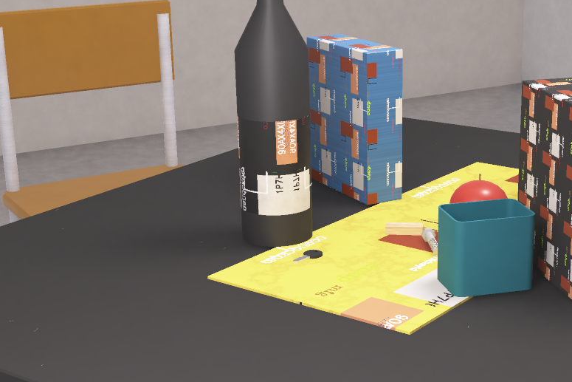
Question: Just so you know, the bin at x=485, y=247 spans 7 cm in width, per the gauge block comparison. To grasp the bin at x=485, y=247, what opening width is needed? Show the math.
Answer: Real size ≈ 7.0 cm (from the question)
There's nothing to calculate: the width is 7.0 cm.
